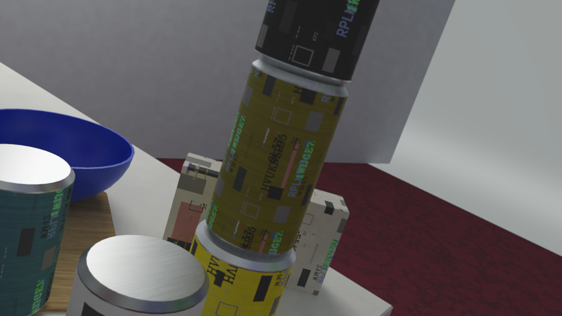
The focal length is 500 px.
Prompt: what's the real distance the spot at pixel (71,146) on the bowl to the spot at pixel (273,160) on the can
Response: approx. 39.8 cm

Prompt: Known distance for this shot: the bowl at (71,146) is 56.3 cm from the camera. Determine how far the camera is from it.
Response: 56.3 cm

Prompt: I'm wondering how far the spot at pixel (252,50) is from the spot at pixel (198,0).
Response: approx. 52.4 cm

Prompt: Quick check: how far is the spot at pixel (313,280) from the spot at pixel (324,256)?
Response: approx. 2.7 cm

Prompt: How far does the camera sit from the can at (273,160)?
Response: approx. 28.2 cm

